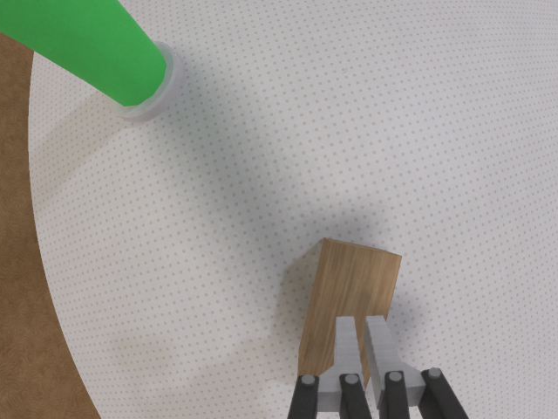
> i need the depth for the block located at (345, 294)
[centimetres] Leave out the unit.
19
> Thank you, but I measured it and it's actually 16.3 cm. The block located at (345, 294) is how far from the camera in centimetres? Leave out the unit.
16.3
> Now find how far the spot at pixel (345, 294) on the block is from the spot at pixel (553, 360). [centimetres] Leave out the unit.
27.5
